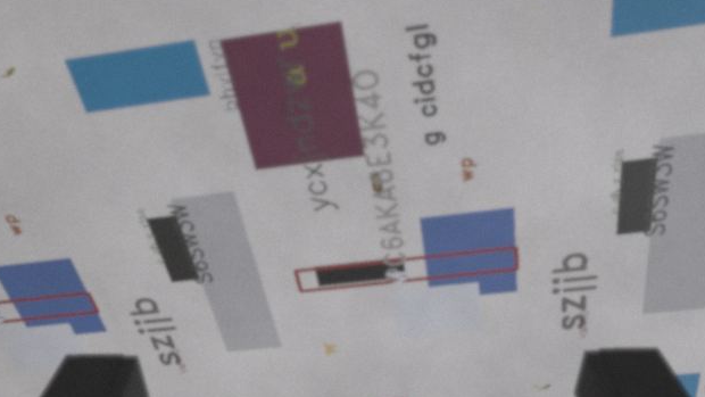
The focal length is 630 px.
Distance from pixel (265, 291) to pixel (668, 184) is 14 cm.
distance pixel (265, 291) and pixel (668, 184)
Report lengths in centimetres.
14 cm
